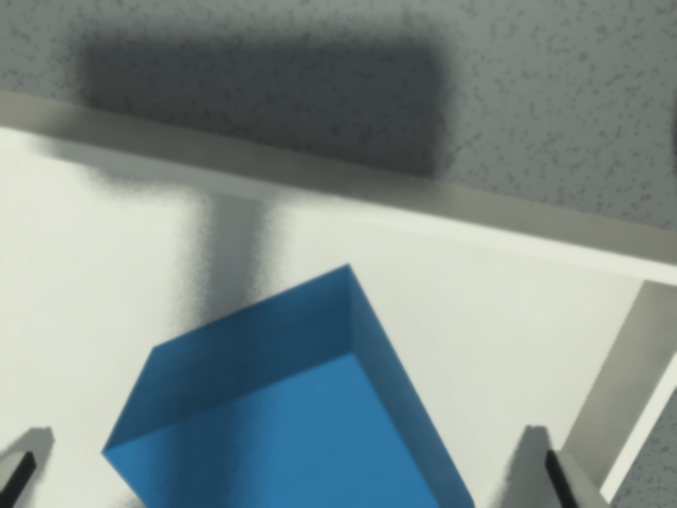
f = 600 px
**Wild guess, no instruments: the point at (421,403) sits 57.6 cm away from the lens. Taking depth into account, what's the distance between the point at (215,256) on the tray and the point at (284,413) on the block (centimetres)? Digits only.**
3.7

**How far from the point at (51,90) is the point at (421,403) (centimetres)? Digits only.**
9.5

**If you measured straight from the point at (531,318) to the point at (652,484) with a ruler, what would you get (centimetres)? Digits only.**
6.2

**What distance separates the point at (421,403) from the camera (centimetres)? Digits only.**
13

